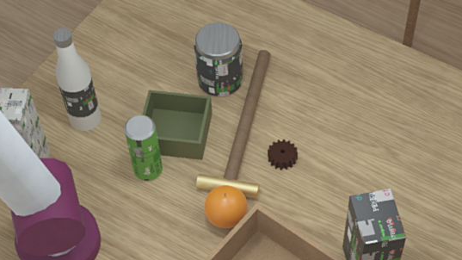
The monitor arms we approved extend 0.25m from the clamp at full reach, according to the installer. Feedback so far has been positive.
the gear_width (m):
0.05
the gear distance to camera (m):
1.65
